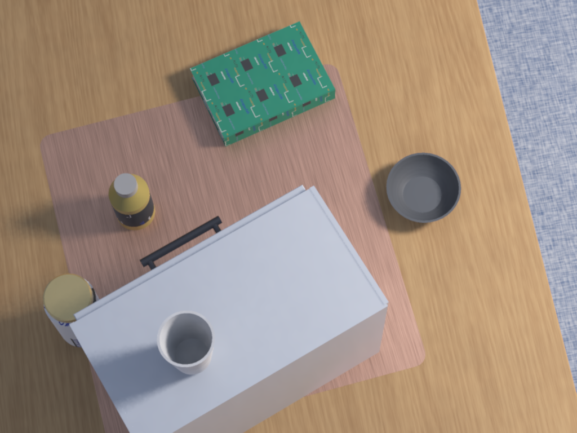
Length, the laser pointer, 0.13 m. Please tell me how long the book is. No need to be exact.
Approximately 0.2 m.
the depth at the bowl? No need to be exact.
Approximately 2 m.
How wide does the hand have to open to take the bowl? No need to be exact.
Approximately 0.1 m.
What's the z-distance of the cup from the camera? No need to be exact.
Approximately 1.7 m.
